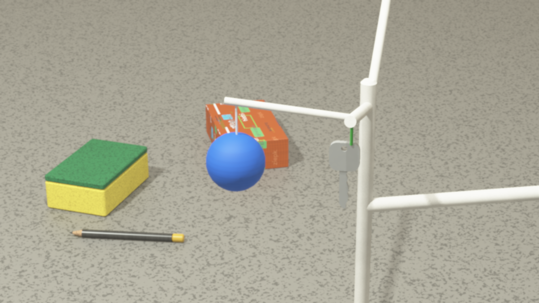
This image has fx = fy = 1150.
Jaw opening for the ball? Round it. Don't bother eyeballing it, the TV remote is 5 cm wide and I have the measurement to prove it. Measured across, the ball comes to 4 cm.
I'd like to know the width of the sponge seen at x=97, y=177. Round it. For the sponge seen at x=97, y=177, the width is 9 cm.
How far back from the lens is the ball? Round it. The camera sees the ball at a depth of 81 cm.
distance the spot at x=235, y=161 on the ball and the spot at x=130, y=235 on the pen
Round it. Straight-line distance, the spot at x=235, y=161 on the ball to the spot at x=130, y=235 on the pen: 32 cm.
